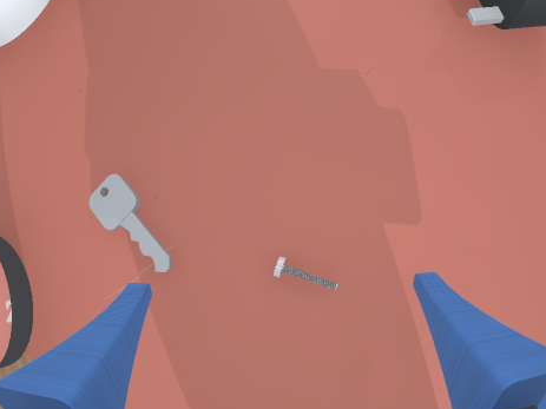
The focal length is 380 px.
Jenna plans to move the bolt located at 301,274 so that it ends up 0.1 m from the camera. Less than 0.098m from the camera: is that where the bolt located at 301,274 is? no
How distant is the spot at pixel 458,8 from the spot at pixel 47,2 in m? 0.217m
